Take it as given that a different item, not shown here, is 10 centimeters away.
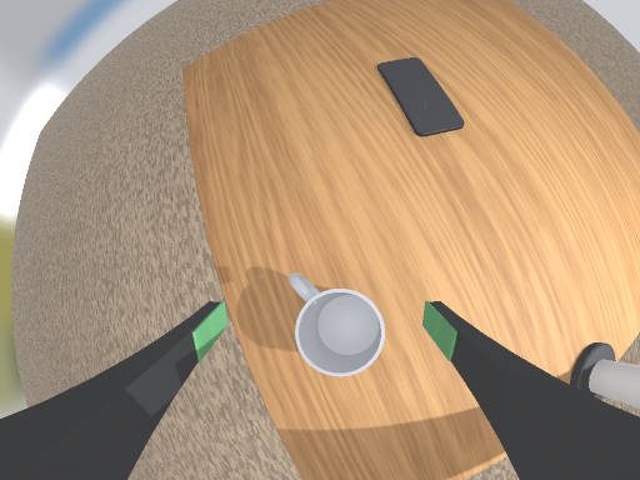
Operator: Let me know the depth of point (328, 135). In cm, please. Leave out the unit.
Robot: 33.7
